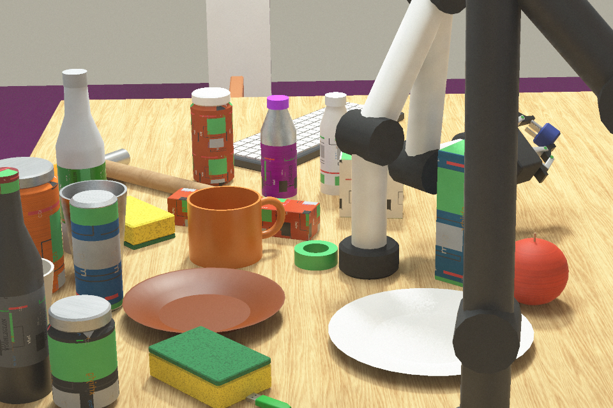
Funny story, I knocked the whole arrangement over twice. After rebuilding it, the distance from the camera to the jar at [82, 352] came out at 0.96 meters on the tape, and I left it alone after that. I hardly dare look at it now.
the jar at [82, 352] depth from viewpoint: 0.96 meters
